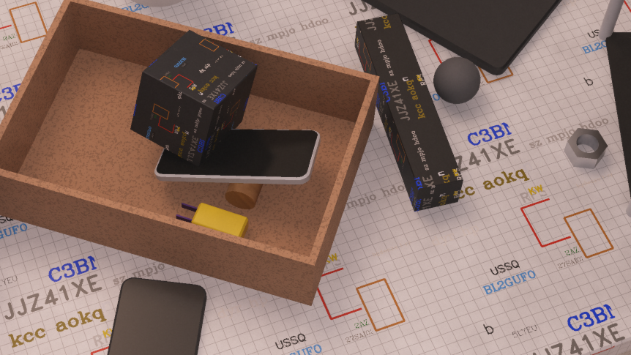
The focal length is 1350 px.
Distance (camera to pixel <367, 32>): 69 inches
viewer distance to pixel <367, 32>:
69 inches
